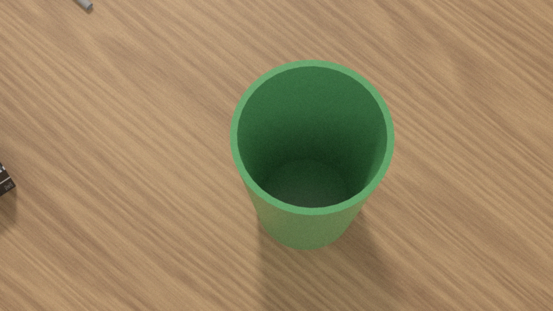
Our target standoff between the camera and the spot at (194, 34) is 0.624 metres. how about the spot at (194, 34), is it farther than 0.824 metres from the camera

No

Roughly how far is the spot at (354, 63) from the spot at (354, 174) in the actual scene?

0.071 metres

